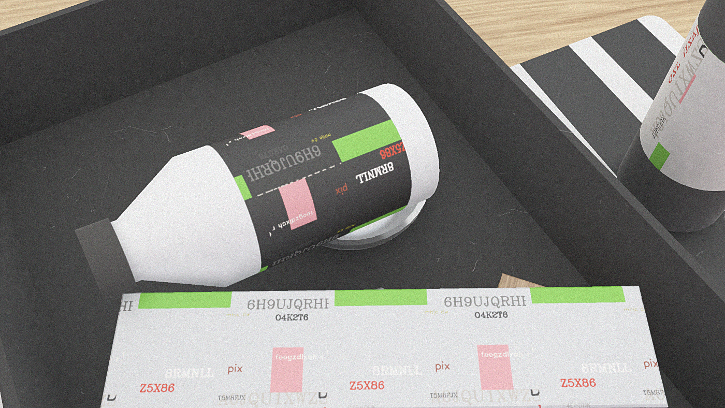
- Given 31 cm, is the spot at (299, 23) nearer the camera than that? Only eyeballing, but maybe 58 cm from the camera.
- no
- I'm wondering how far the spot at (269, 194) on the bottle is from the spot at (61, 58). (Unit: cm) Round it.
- 19 cm
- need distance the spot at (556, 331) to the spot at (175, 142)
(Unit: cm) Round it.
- 25 cm
